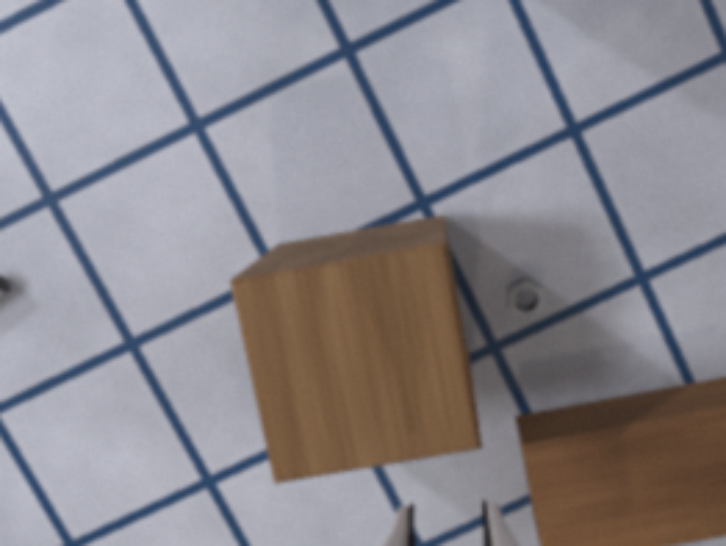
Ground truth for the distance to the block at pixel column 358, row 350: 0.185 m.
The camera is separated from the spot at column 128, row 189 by 0.243 m.
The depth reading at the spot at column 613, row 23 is 0.212 m.
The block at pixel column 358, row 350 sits 0.185 m from the camera.
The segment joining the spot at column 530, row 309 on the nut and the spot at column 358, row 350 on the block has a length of 0.075 m.
